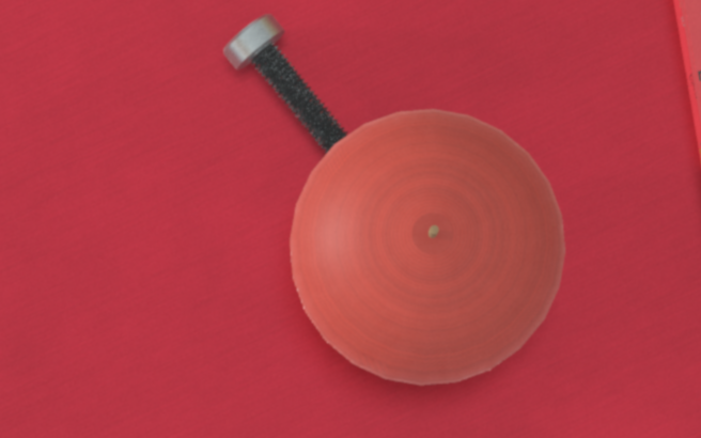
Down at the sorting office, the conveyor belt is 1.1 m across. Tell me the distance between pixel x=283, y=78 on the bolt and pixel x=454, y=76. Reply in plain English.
Around 0.054 m.
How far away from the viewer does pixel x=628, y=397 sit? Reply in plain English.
Depth: 1.146 m.
